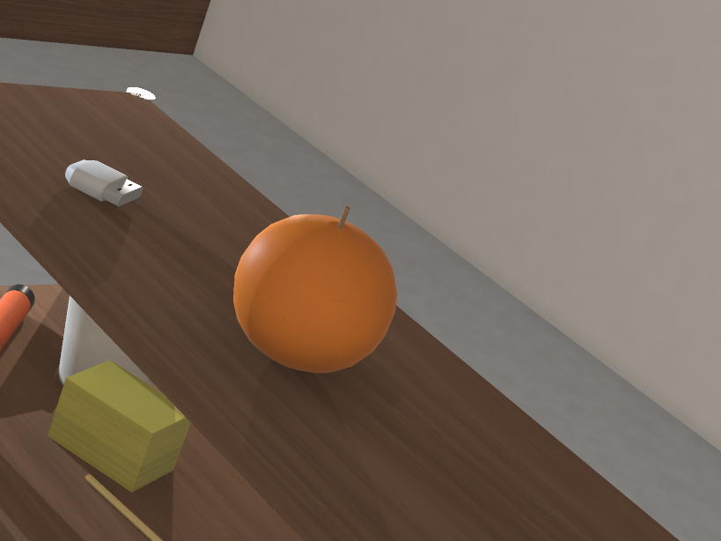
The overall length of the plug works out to 0.039 m.
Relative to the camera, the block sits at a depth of 0.839 m.
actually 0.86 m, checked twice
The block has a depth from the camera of 0.86 m.
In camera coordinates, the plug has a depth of 0.832 m.
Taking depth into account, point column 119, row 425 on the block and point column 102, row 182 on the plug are 0.136 m apart.
